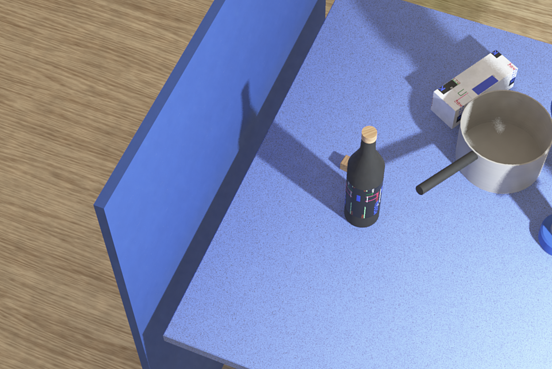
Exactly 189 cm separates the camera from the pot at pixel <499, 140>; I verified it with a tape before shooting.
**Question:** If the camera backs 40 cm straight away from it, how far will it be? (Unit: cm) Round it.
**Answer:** 229

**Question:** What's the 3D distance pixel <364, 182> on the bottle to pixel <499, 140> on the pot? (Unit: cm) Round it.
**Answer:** 33

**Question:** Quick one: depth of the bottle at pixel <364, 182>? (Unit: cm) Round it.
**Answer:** 169

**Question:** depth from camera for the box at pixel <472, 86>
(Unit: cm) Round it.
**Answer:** 189

